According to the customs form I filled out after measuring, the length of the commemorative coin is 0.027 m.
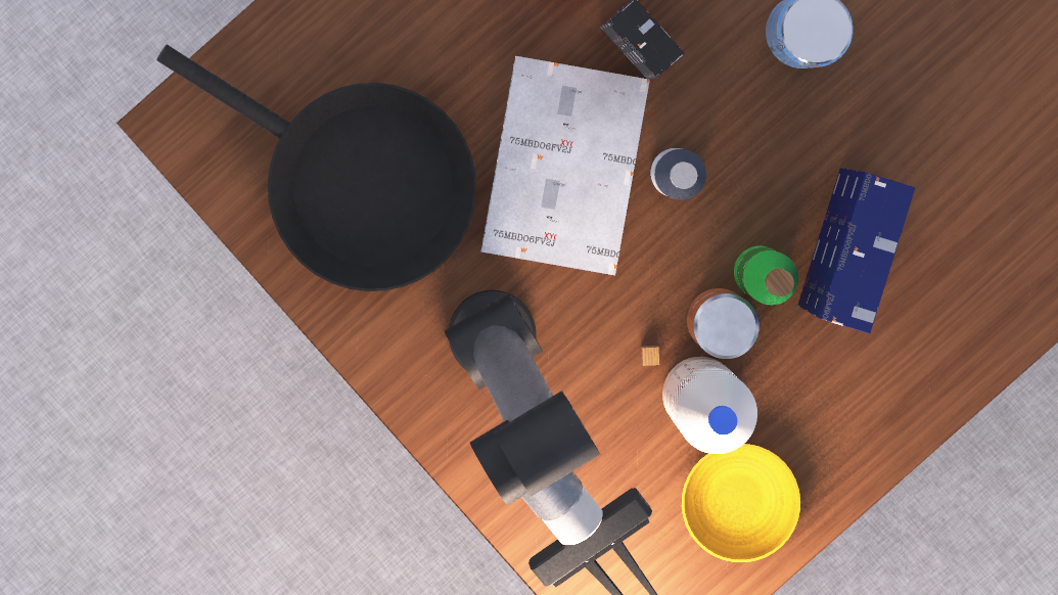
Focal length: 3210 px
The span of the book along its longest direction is 0.23 m.
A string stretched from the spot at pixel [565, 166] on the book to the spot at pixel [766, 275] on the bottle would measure 0.3 m.
